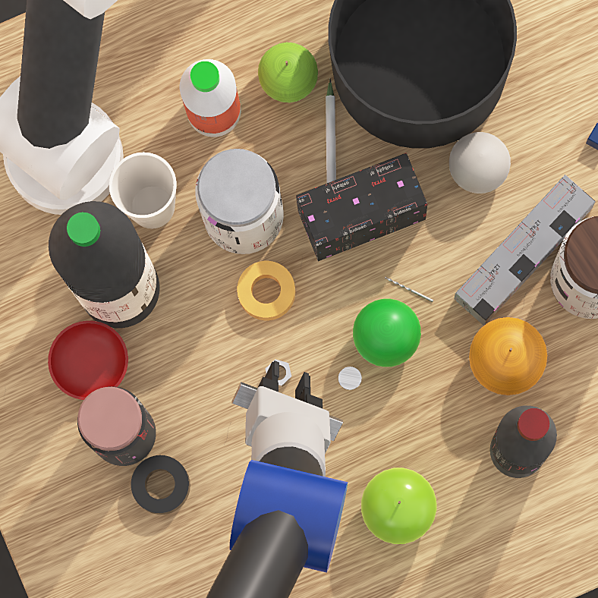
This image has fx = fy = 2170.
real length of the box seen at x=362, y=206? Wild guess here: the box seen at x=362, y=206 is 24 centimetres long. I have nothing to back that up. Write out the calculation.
Distance from the camera ≈ 229.5 cm
Opposite edges: (305, 229), (419, 185)
Size in the image = √((419 − 305)² + (229 − 185)²) = 122 px
Physical size = distance from the camera × size in the image ÷ focal length = 229.5 × 122 ÷ 2170 = 12.9 cm
